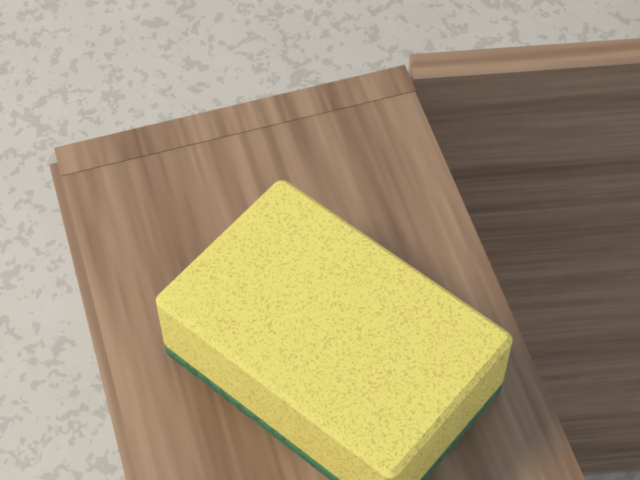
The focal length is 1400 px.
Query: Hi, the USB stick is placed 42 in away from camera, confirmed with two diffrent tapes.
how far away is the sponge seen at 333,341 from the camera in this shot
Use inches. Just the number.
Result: 18.8
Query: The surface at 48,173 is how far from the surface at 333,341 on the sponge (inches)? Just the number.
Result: 26.7
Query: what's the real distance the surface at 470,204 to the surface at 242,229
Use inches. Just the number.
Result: 7.8
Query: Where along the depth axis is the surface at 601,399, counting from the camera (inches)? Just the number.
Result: 34.2
